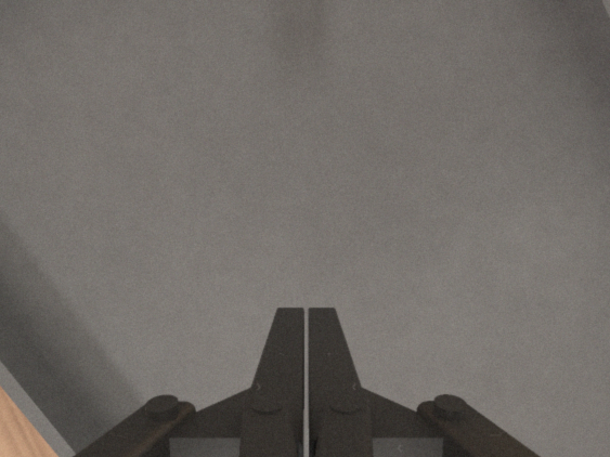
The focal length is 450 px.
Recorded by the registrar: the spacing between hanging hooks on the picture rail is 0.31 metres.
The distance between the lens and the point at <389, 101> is 0.14 metres.
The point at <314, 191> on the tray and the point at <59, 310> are 0.09 metres apart.
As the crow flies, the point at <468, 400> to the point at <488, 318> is 0.03 metres.
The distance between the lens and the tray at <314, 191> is 0.15 metres.
